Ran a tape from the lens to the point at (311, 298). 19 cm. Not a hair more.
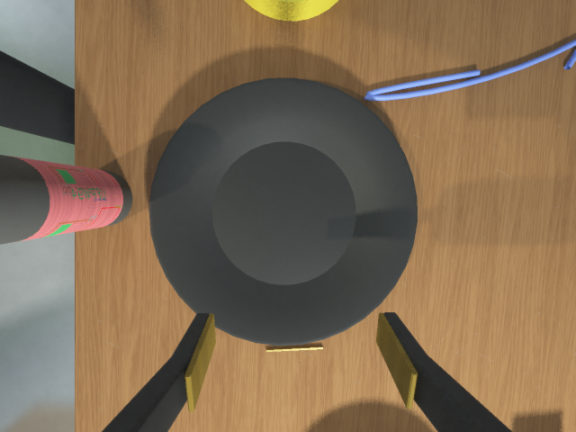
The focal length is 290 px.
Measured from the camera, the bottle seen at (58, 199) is 13 cm away.
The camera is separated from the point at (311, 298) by 19 cm.
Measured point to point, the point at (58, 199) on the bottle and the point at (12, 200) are 2 cm apart.
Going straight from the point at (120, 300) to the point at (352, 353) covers 16 cm.
